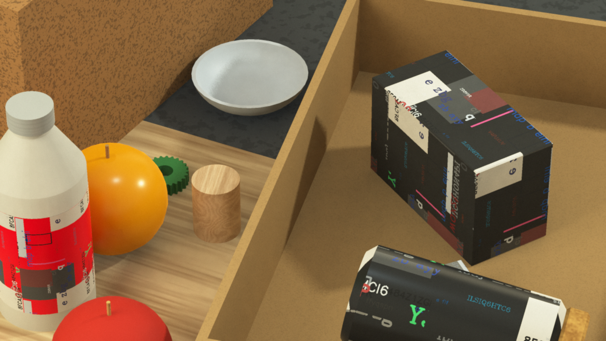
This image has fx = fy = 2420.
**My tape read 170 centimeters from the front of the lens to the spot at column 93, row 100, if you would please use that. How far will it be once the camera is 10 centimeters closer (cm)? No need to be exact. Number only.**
160

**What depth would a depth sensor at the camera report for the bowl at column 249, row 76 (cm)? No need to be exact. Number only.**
181

